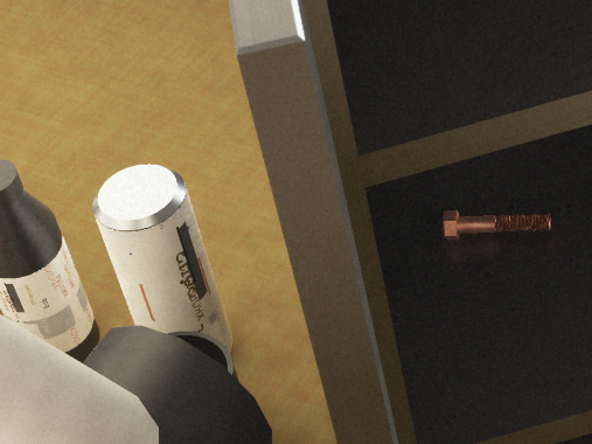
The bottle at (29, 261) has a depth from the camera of 93.4 cm.
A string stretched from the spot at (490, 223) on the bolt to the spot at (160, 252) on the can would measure 22.2 cm.
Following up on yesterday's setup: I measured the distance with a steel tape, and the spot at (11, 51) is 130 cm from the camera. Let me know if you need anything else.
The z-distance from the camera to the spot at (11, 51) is 130 cm.
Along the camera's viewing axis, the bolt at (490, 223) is 77.4 cm out.
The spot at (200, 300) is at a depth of 96.6 cm.
